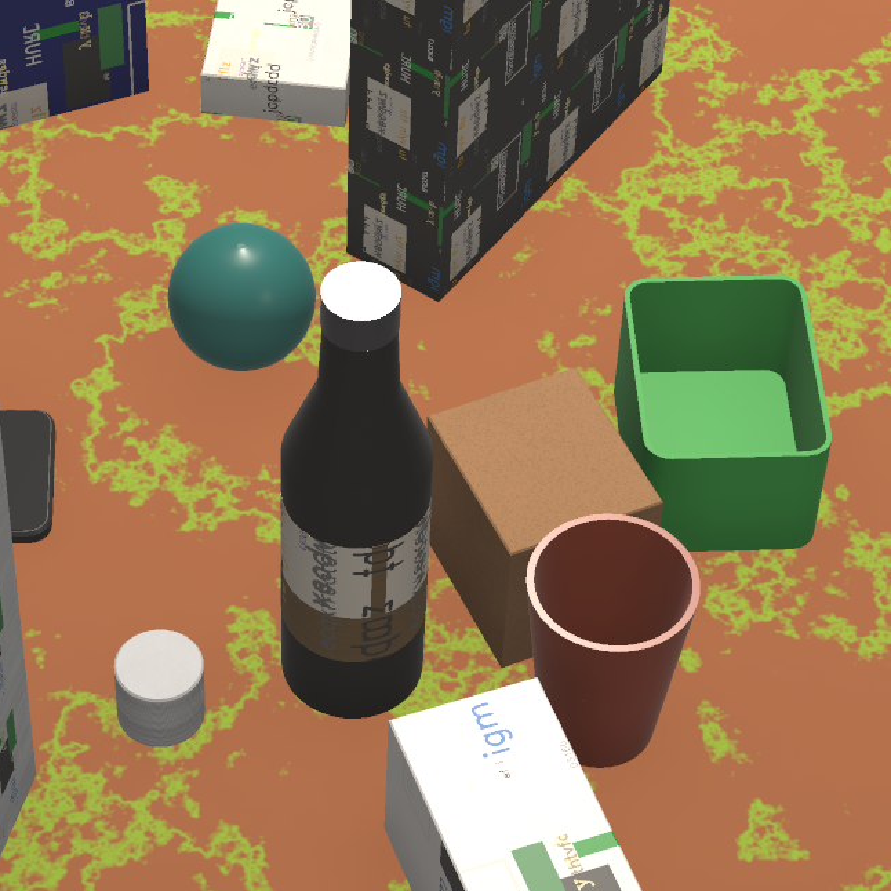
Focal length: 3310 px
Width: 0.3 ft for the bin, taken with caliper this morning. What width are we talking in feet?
0.3

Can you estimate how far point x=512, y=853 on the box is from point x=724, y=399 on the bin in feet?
1

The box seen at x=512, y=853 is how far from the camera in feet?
4.1

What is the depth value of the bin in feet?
4.9

